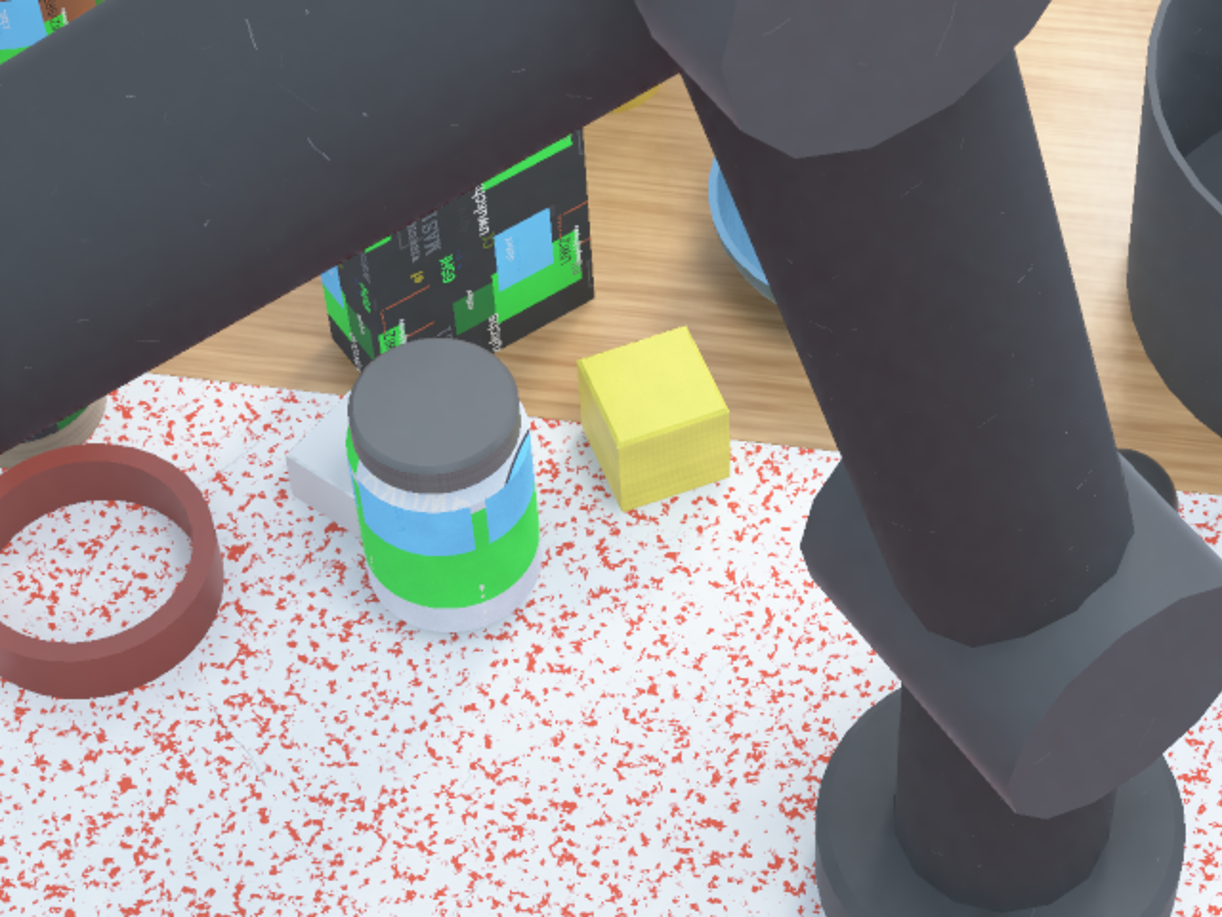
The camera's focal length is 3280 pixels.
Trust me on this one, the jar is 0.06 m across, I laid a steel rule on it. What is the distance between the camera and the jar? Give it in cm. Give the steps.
True span = 6.0 cm (your figure)
Edges: (356, 497), (534, 471)
Span in the image = √((534 − 356)² + (497 − 471)²) = 180 px
Depth = focal length × true span / span in the image = 3280 × 6.0 / 180 = 109.3 cm
